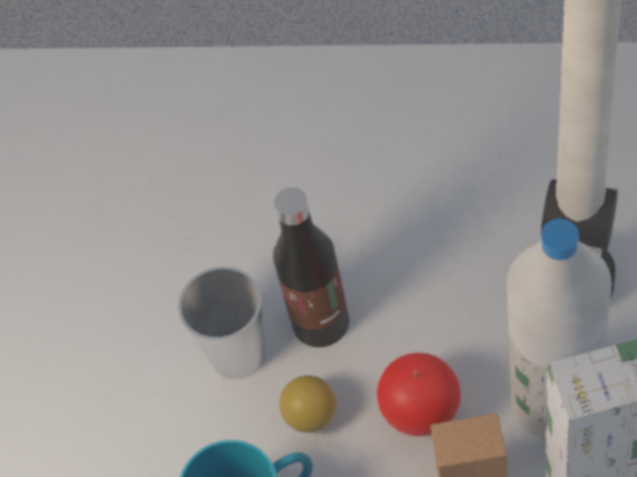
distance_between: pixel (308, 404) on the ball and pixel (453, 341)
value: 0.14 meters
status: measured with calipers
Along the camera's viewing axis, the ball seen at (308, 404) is 1.2 meters out.
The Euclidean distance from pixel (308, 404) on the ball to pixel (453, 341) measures 0.14 meters.
